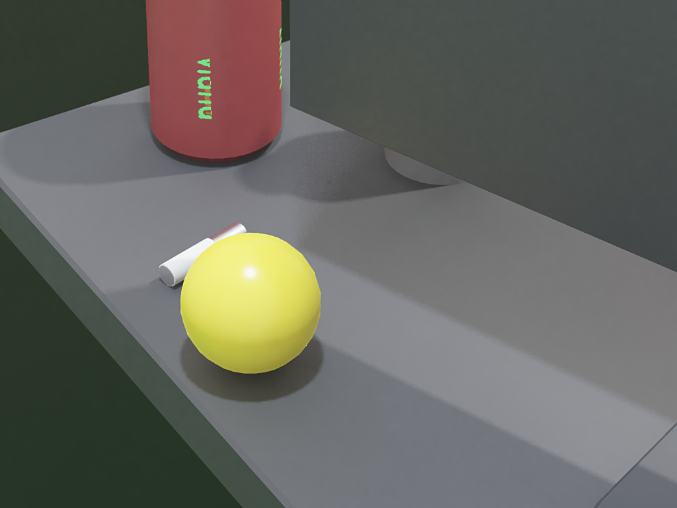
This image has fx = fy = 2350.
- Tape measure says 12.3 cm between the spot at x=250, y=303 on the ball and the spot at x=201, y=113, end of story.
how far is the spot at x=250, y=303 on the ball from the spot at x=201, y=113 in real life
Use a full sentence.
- A straight line from the spot at x=250, y=303 on the ball to the spot at x=201, y=113 would be 12.3 cm long.
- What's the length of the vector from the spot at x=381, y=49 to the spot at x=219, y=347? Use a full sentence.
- The segment joining the spot at x=381, y=49 and the spot at x=219, y=347 has a length of 10.2 cm.
